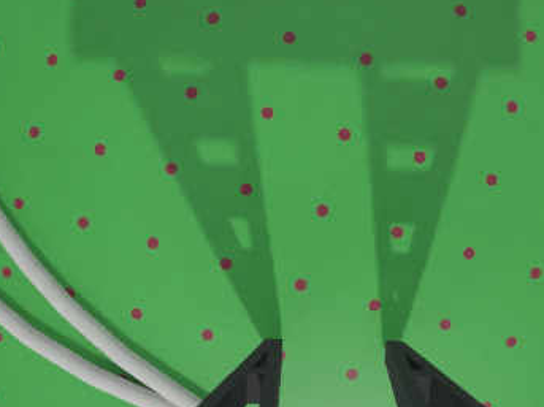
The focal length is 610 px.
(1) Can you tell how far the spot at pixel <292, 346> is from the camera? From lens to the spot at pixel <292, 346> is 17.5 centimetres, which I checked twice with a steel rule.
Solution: 17.5 centimetres
